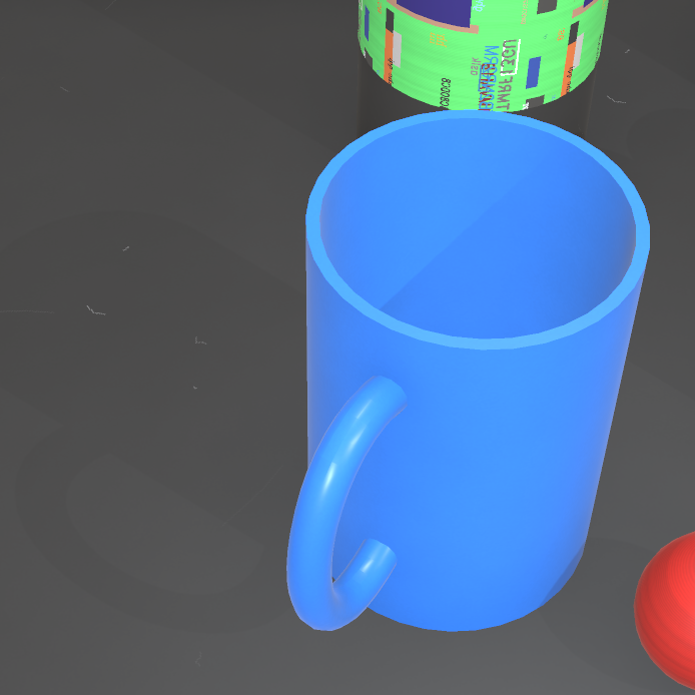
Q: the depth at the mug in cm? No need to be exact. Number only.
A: 35
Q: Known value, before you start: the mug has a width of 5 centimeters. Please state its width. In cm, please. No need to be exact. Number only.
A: 5
